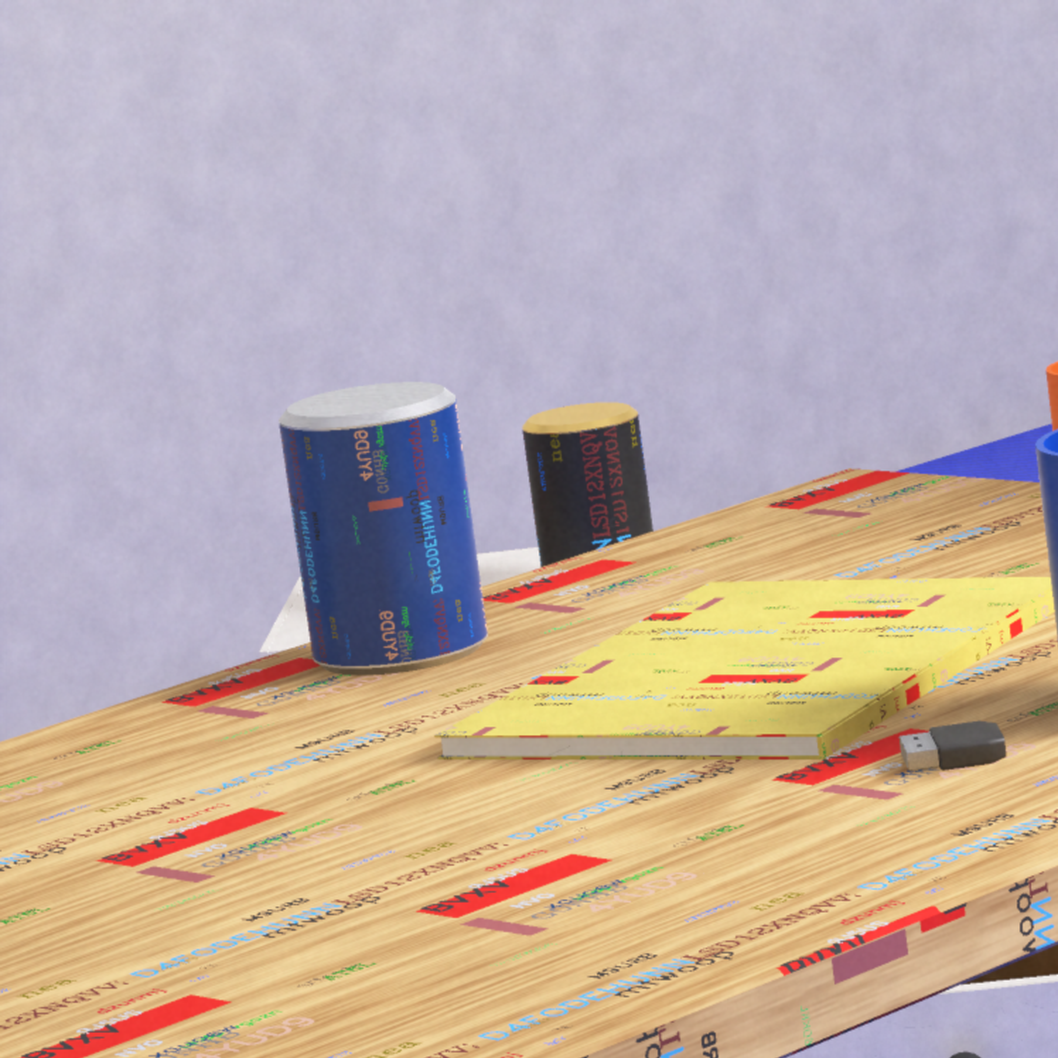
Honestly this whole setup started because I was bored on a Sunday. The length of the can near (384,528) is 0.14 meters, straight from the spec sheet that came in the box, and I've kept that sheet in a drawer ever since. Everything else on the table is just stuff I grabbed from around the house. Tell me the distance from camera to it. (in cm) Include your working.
True size ≈ 14.0 cm (given)
Endpoints: (363, 387), (404, 671)
Size in pixels = √((404 - 363)² + (671 - 387)²) = 287 px
Focal length ≈ 5890 px
Depth = focal length × true size / size in pixels = 5890 × 14.0 / 287 = 287.3 cm
